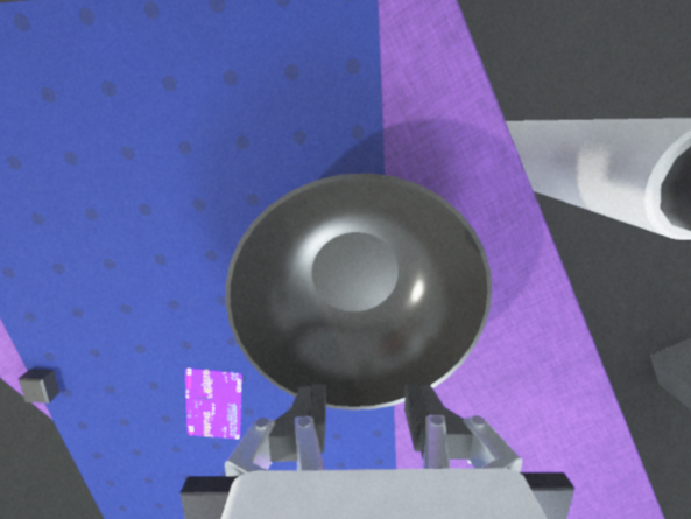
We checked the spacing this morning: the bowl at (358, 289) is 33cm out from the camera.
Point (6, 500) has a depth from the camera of 144cm.
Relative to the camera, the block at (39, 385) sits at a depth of 34.6cm.
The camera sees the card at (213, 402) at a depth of 38.2cm.
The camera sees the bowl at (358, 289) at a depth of 33cm.
